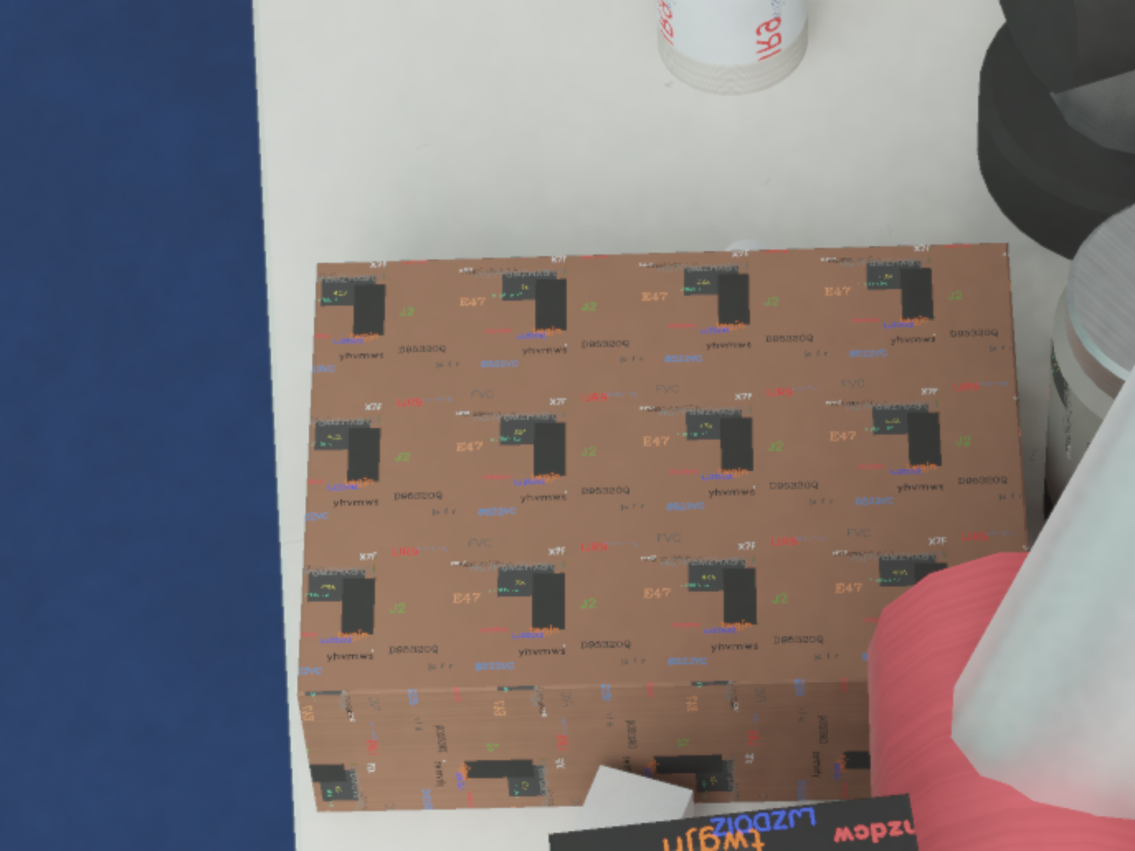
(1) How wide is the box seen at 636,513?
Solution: 0.21 m
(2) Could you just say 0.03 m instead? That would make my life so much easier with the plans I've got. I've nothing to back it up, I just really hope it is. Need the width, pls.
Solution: 0.21 m
